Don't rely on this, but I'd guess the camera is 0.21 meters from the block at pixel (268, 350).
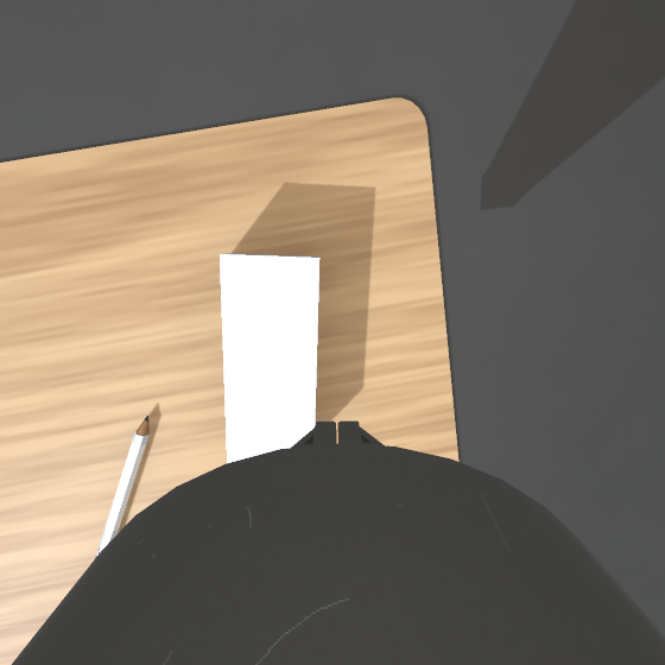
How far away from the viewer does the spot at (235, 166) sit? Roughly 0.158 meters.
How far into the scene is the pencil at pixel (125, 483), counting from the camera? Roughly 0.183 meters.
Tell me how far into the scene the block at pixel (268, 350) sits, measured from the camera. Roughly 0.156 meters.
